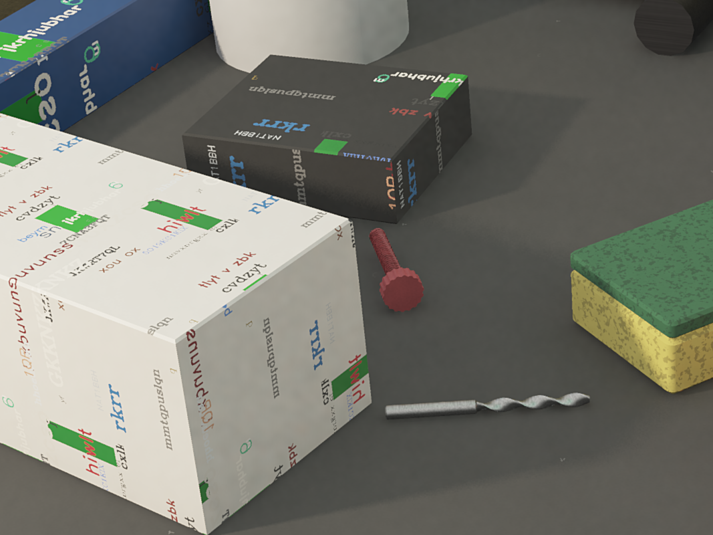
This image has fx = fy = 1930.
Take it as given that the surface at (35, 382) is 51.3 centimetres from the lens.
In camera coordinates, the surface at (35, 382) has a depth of 51.3 centimetres.
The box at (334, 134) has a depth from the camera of 63.4 centimetres.
